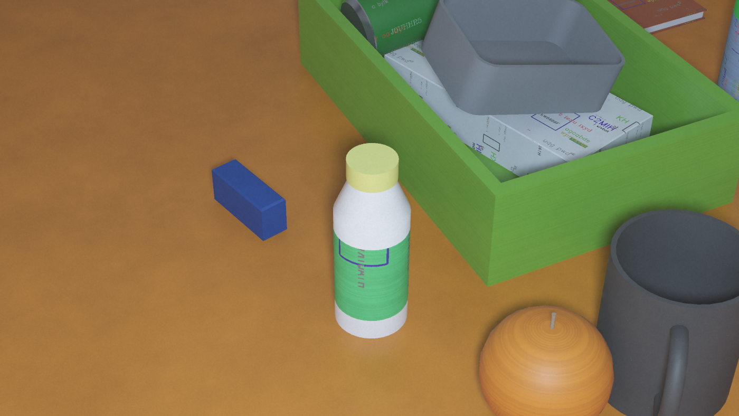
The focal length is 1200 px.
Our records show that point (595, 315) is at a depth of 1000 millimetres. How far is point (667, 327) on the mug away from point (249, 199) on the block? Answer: 391 millimetres.
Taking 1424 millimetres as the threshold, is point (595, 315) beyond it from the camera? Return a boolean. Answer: False
